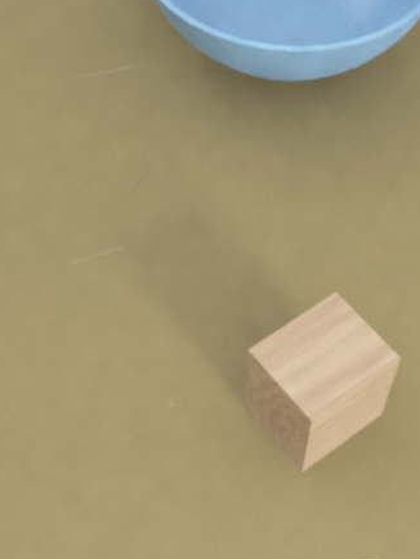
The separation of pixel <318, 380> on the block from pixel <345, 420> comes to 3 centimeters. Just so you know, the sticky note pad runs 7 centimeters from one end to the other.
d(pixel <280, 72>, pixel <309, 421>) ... 21 centimeters
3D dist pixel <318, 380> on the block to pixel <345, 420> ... 3 centimeters
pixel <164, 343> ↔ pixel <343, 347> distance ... 10 centimeters
